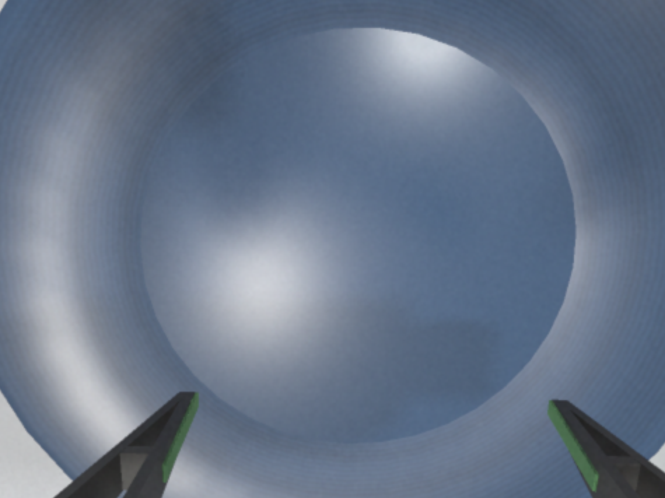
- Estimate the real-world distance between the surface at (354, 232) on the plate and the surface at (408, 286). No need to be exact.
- approximately 0.03 m
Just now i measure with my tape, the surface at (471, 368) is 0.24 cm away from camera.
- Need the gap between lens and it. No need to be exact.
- About 0.24 m, going by the photo. Is 0.24 cm a typo?
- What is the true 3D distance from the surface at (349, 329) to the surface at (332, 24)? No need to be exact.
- approximately 0.11 m
